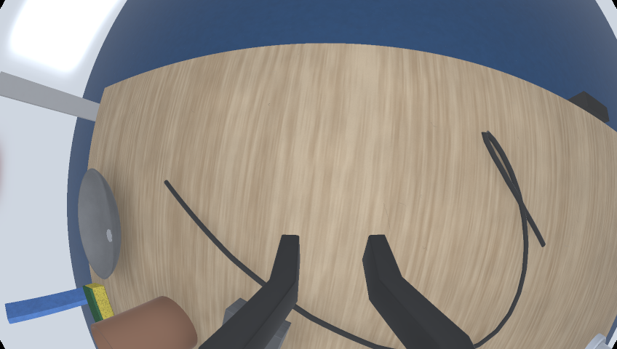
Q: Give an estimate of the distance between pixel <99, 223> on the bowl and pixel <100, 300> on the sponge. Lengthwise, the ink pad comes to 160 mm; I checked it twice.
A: approx. 154 mm
